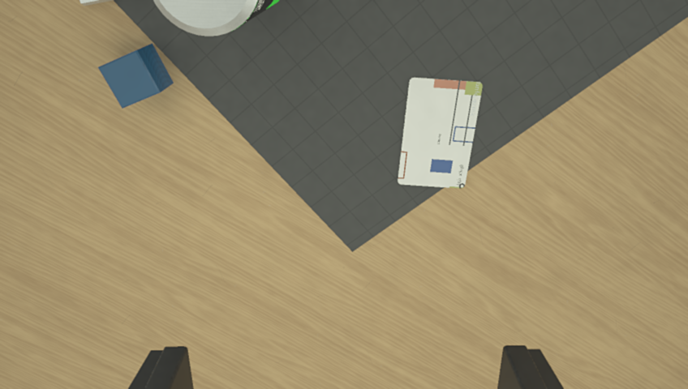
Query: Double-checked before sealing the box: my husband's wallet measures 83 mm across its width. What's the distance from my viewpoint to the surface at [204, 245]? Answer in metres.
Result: 0.45 metres.
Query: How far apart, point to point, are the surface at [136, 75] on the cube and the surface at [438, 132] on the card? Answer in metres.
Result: 0.222 metres.
